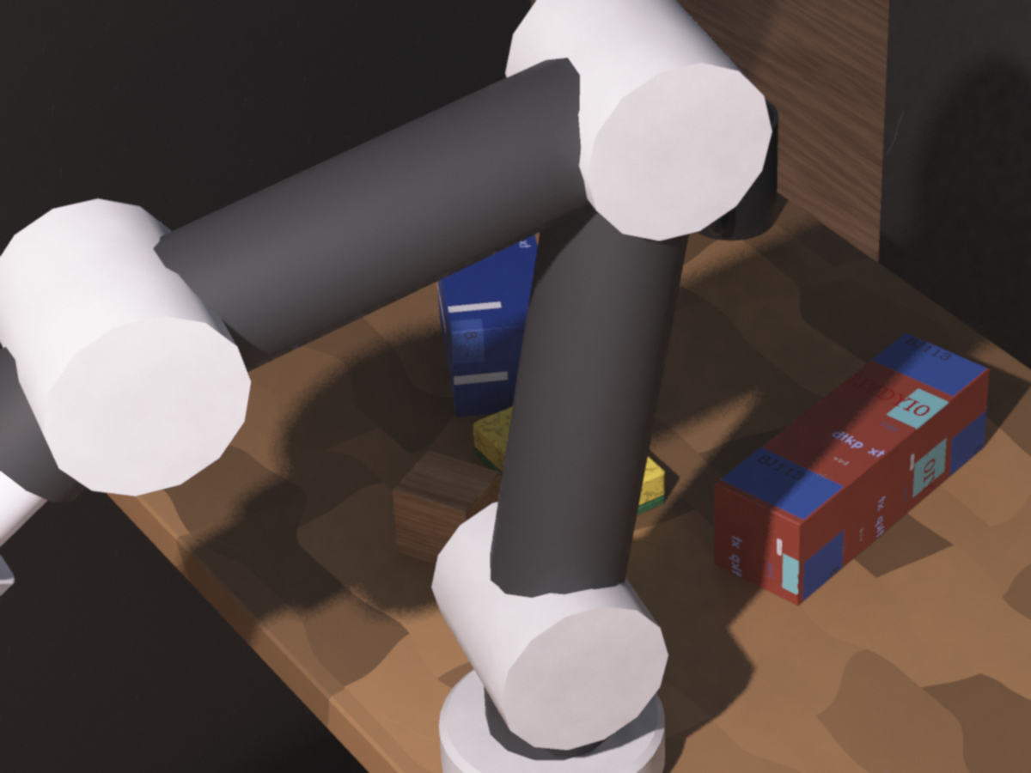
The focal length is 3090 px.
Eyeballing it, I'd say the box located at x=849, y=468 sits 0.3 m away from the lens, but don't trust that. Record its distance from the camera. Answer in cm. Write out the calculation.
Real size: about 9.0 cm
Endpoints: (805, 412), (897, 521)
Apparent size = sqrt((897 - 805)^2 + (521 - 412)^2) = 143 px
Depth = focal length * real size / apparent size = 3090 * 9.0 / 143 = 194.5 cm
